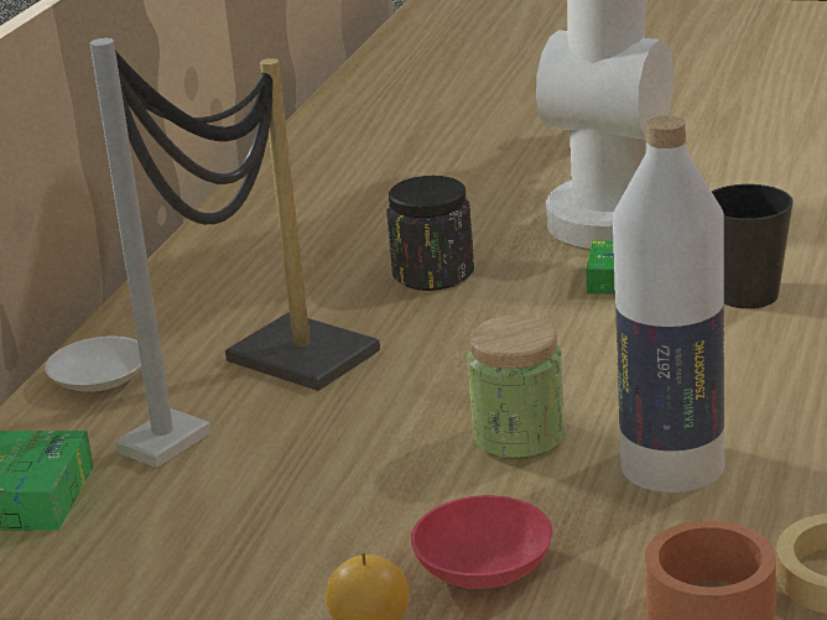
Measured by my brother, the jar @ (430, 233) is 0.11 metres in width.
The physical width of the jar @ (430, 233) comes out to 0.11 metres.
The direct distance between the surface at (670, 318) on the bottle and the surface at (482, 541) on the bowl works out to 0.3 metres.
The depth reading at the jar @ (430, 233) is 2.38 metres.
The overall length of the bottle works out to 0.41 metres.
